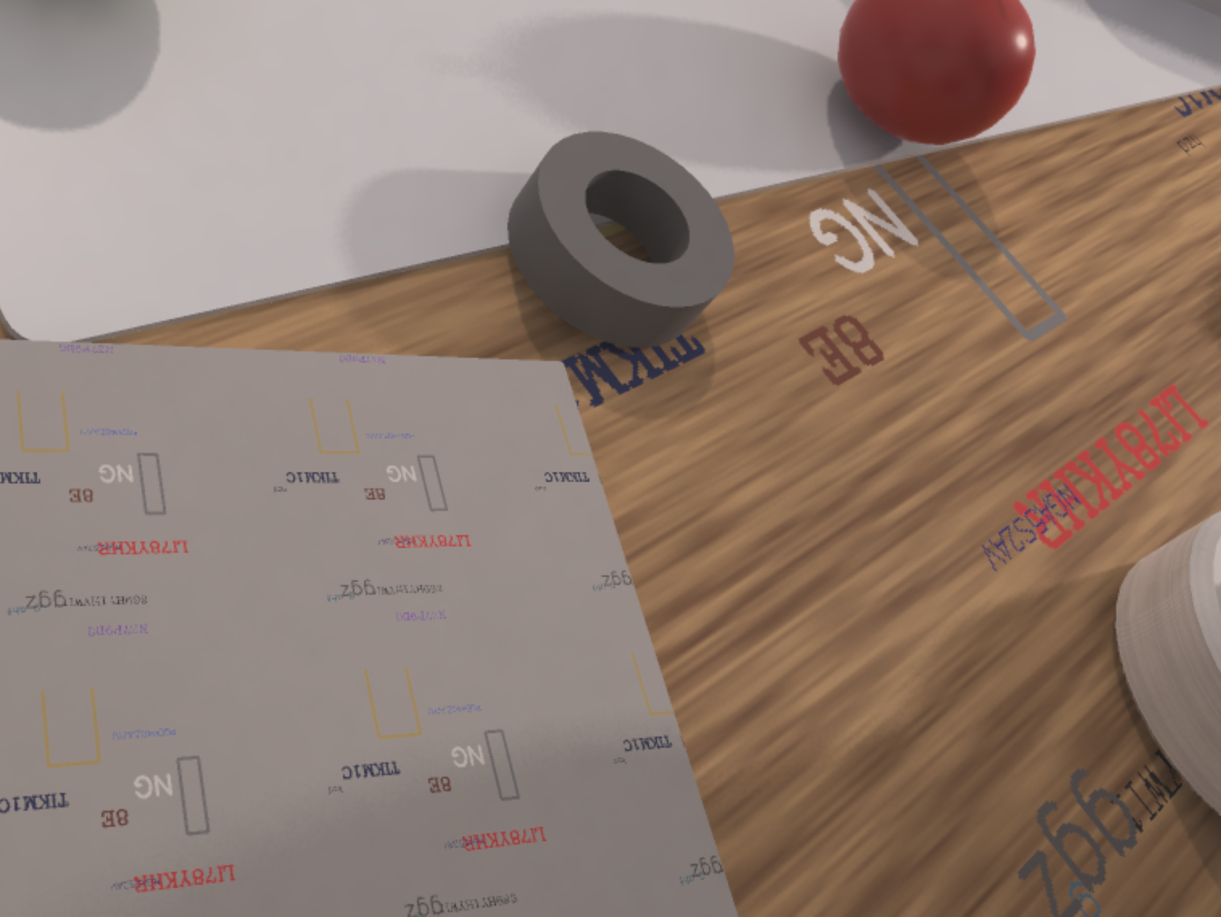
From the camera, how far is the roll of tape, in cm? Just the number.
38.5

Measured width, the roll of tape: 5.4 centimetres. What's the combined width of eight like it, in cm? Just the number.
43.2

